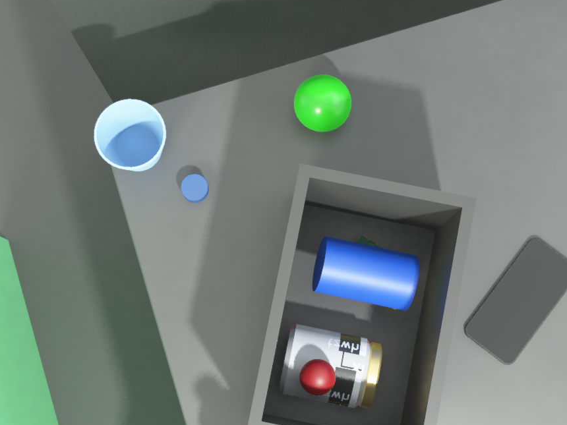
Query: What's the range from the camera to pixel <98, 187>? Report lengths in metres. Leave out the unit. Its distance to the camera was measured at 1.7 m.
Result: 1.7
